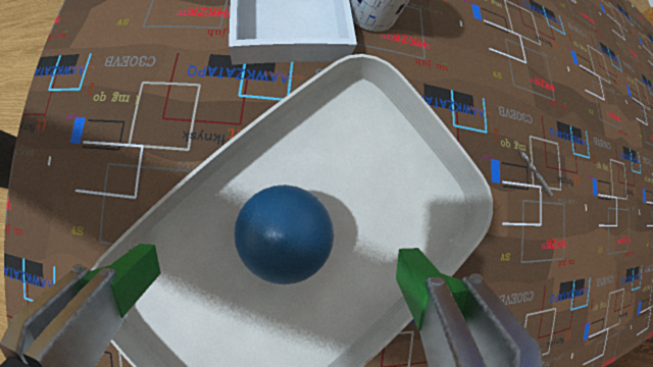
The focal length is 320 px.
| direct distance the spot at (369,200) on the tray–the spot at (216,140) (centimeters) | 13.4 |
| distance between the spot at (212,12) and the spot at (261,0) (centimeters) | 4.8 |
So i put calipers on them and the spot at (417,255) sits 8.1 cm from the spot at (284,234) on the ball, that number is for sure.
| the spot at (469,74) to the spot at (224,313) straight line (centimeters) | 32.8 |
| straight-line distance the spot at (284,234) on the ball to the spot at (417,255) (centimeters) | 8.1 |
